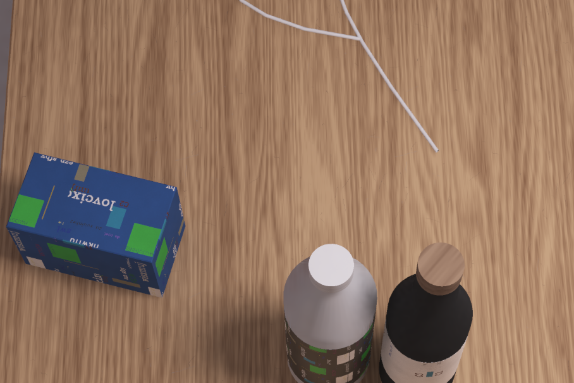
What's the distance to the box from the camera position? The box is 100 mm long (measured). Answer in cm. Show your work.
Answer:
Actual span = 10.0 cm, as given
Endpoints: (14, 203), (178, 244)
Span in pixels = sqrt((178 - 14)**2 + (244 - 203)**2) = 169 px
Focal length ~ 1400 px
Distance = focal length * actual span / span in pixels = 1400 * 10.0 / 169 = 82.8 cm
